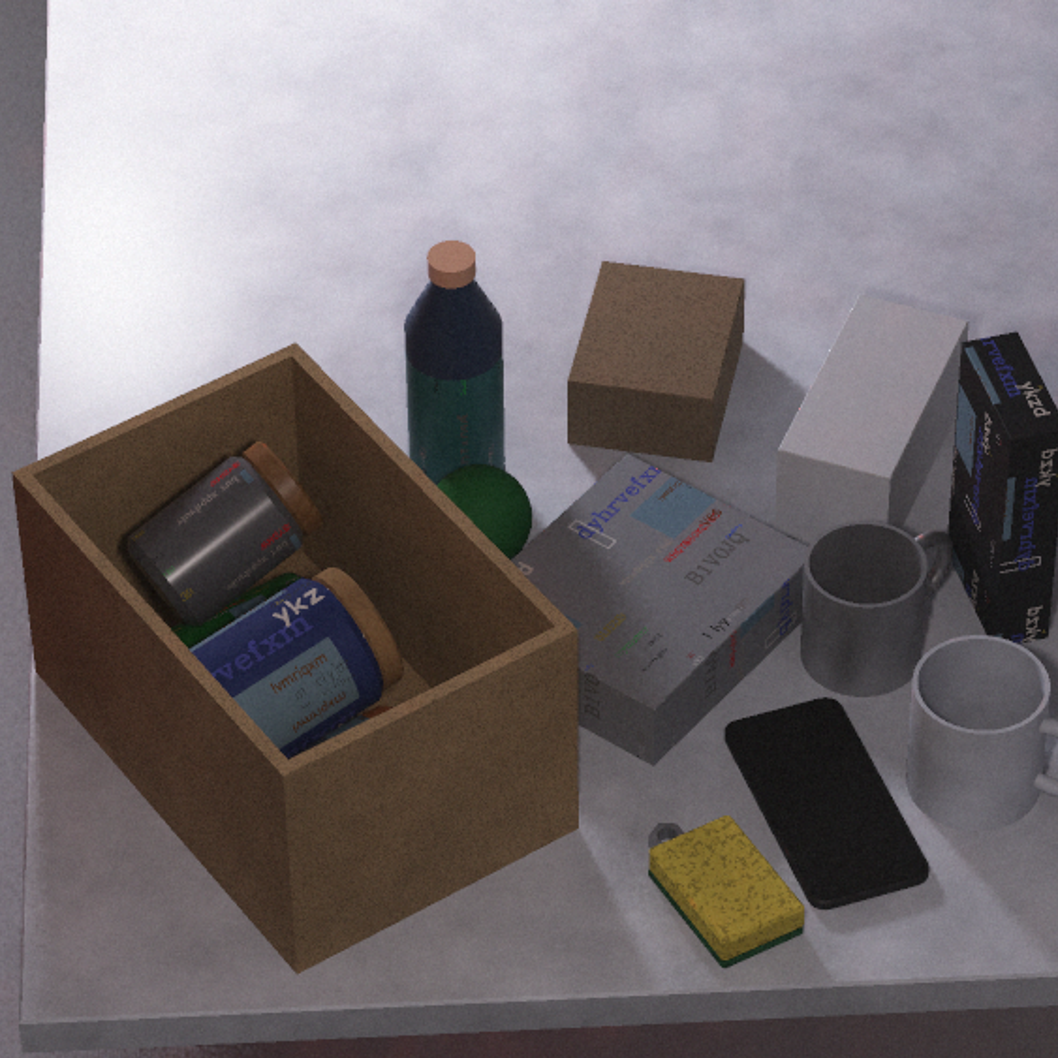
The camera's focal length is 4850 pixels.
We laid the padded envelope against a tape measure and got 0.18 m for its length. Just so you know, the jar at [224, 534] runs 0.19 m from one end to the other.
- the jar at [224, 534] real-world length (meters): 0.19
